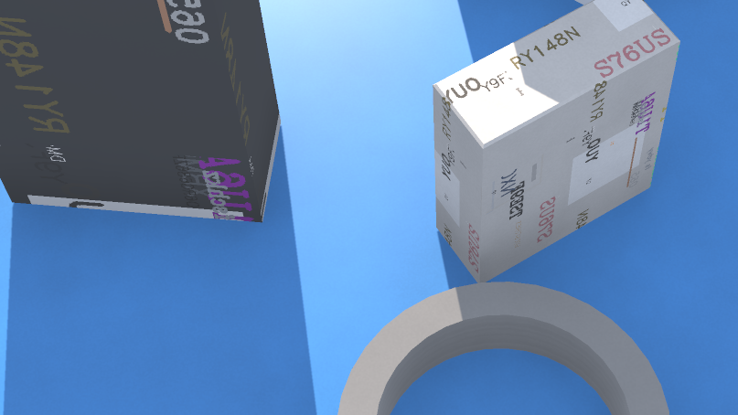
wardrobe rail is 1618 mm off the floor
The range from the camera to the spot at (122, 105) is 462 mm.
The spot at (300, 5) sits 562 mm from the camera.
